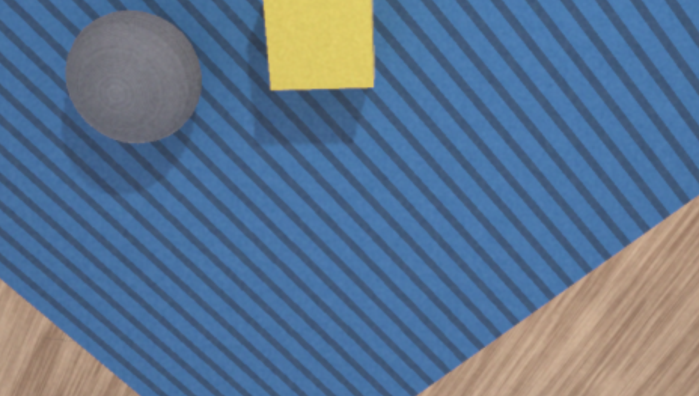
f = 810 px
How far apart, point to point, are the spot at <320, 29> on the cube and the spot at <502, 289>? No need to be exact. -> 7 inches.
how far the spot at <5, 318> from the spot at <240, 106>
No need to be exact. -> 7 inches.
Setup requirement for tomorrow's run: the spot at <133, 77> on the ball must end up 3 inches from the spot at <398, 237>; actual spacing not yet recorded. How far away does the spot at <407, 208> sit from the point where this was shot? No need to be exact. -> 16 inches.
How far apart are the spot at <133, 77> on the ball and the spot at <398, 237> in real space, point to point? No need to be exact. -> 6 inches.
